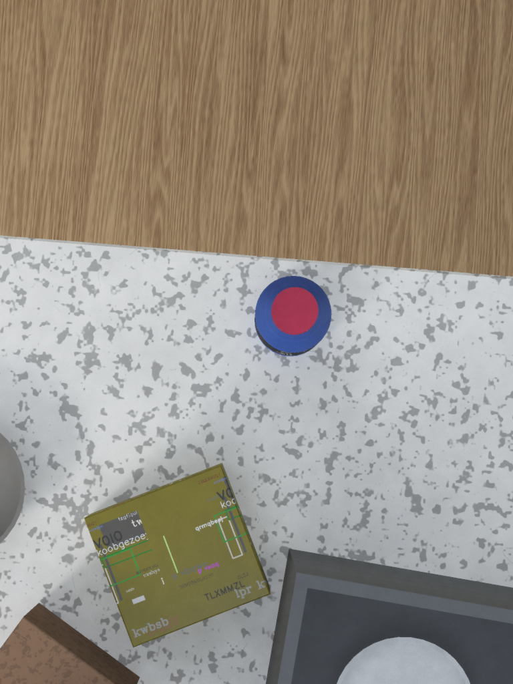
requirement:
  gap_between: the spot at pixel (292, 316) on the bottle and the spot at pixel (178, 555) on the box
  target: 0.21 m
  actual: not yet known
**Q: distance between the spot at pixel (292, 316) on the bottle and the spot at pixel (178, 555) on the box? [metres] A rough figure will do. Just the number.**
0.18

